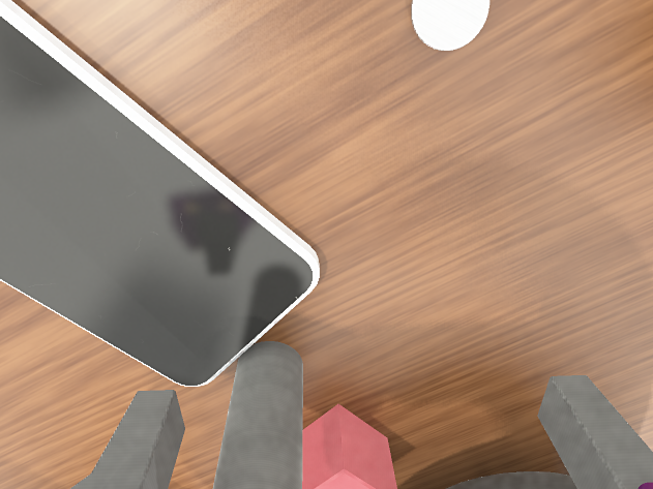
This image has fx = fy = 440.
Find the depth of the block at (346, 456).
~0.149 m.

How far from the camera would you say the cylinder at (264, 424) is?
~0.122 m.

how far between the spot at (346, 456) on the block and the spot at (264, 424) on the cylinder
~0.042 m.

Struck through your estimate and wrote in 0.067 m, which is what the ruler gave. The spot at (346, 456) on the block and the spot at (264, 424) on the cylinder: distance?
0.067 m.

